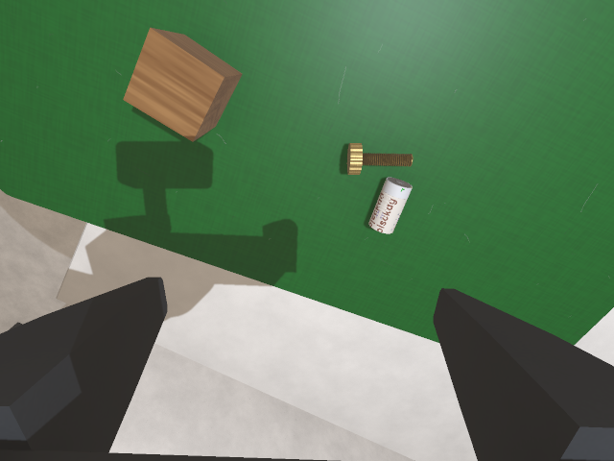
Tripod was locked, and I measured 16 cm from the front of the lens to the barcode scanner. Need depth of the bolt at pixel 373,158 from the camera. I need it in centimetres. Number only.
30.7
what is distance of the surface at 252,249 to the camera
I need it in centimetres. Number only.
37.3
